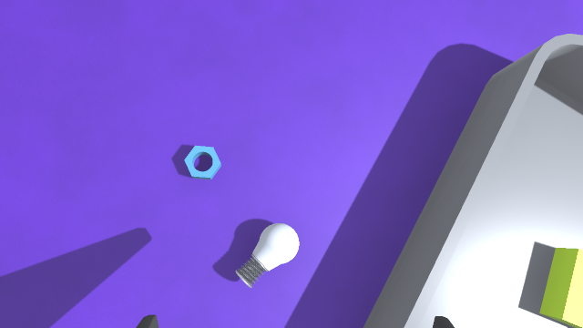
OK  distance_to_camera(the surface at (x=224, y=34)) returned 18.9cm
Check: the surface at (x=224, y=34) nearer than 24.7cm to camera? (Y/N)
Y
